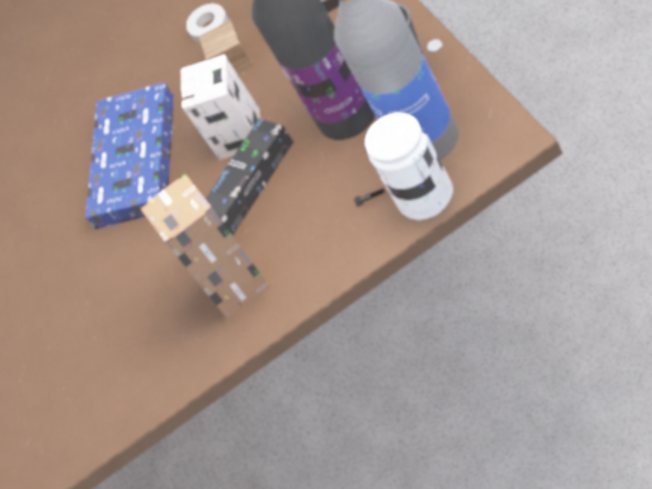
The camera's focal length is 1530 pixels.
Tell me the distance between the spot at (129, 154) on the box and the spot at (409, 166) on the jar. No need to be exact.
0.5 meters.
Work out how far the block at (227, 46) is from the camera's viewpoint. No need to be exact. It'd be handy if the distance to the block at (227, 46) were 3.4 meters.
2.2 meters.
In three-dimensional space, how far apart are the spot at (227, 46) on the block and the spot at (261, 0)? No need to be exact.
0.3 meters.
